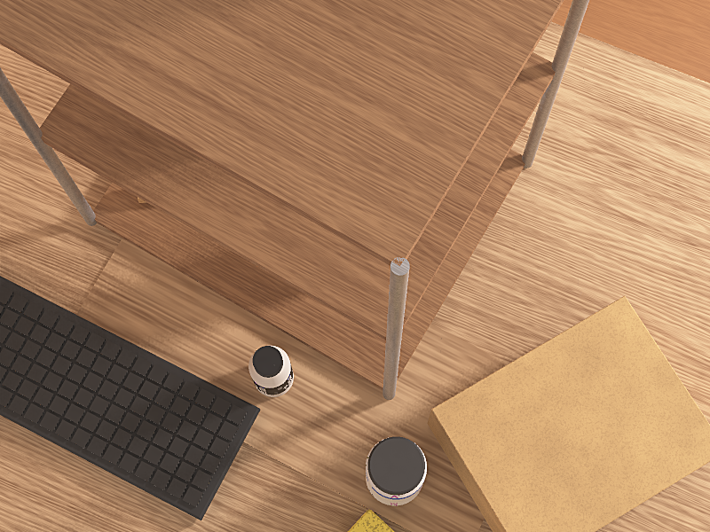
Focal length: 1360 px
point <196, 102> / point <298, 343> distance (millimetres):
523
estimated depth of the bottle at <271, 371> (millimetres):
1356
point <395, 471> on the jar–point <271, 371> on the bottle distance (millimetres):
159
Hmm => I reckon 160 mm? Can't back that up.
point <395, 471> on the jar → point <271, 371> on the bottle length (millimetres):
159
